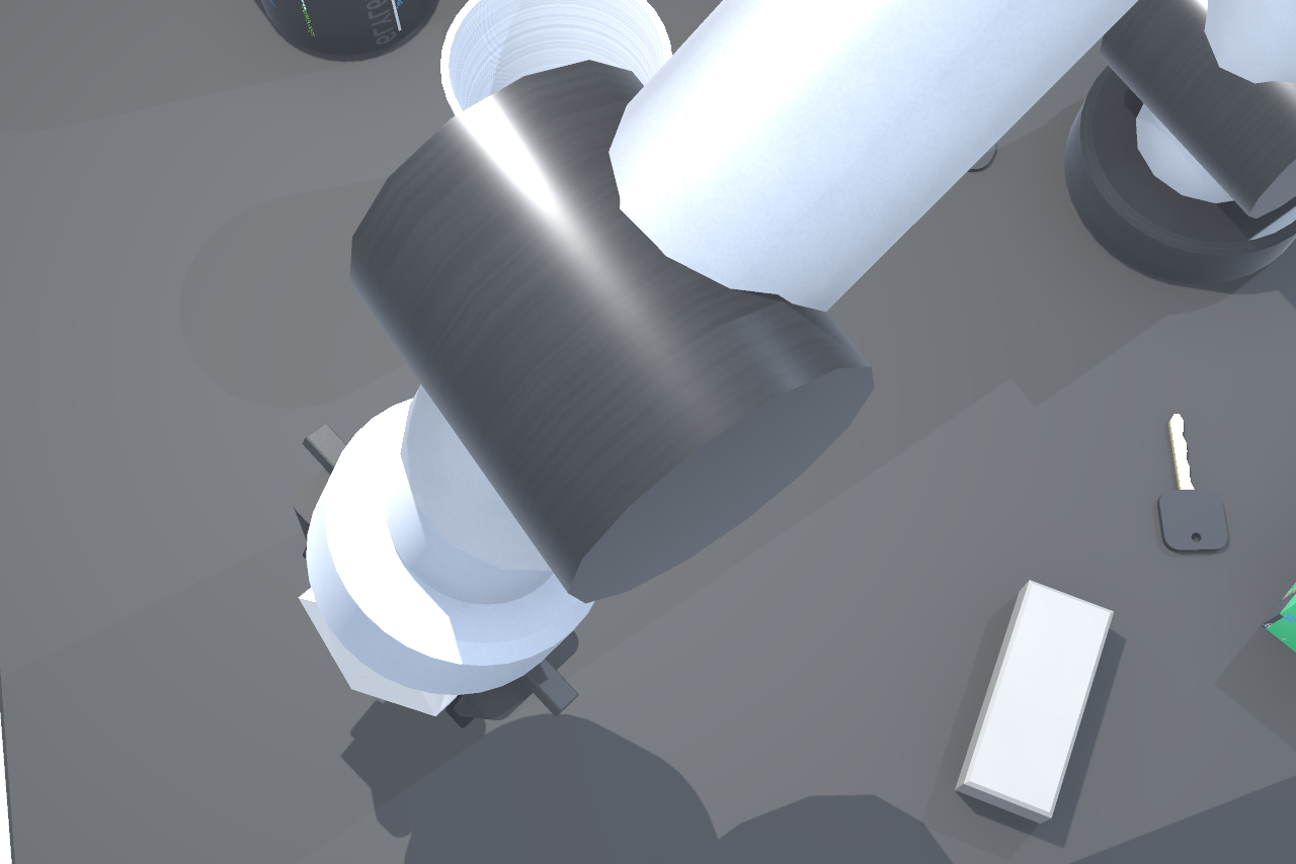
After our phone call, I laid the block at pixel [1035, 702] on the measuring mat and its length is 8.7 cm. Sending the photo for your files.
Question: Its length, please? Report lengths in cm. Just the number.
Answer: 8.7

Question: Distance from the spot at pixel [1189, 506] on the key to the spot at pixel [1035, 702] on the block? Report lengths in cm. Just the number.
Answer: 11.3

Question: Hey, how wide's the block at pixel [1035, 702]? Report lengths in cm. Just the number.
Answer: 3.6

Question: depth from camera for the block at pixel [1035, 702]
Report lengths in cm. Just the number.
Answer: 60.5

